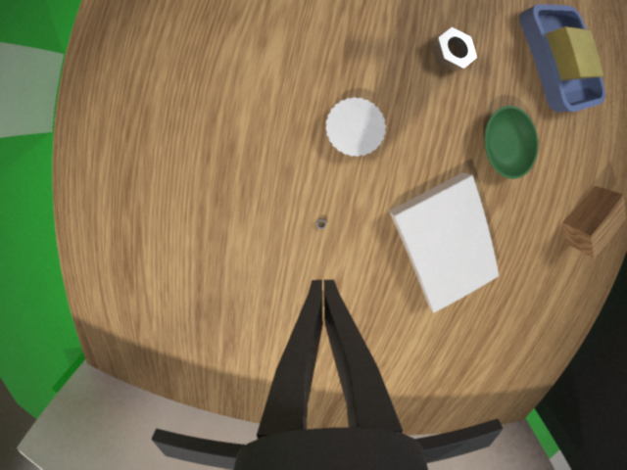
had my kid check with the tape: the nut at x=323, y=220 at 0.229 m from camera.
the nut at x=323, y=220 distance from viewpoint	0.229 m
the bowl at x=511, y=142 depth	0.203 m
